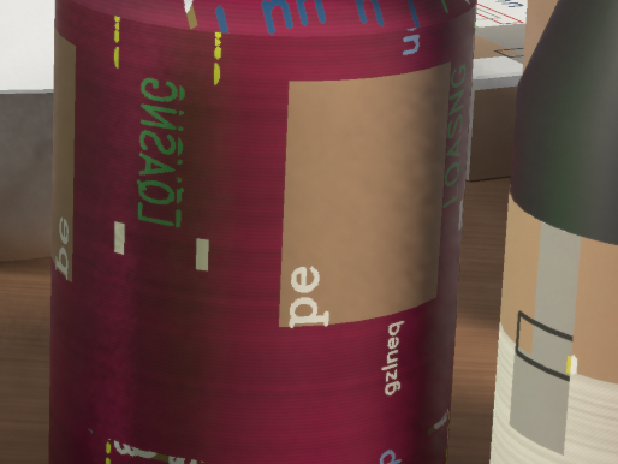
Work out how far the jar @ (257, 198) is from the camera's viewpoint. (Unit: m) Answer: 0.39 m
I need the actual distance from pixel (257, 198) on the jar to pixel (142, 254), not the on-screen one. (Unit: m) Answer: 0.023 m
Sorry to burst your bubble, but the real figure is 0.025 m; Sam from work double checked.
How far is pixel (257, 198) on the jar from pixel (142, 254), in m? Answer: 0.025 m
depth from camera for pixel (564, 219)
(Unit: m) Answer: 0.345 m
